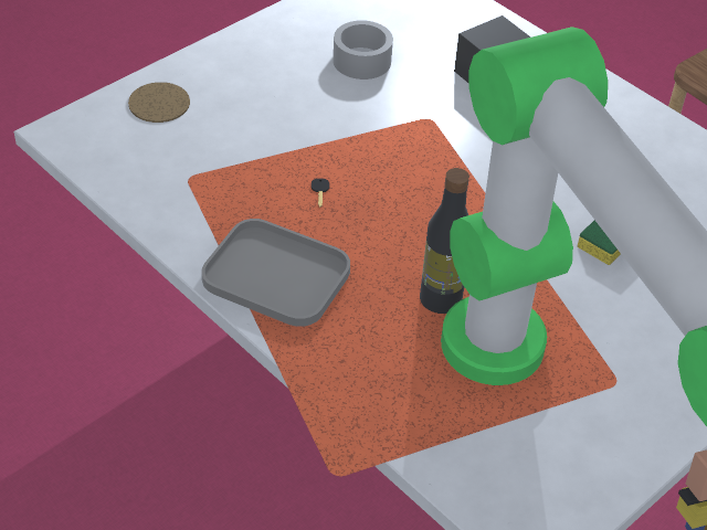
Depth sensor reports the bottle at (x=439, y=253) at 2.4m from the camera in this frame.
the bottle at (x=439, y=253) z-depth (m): 2.4
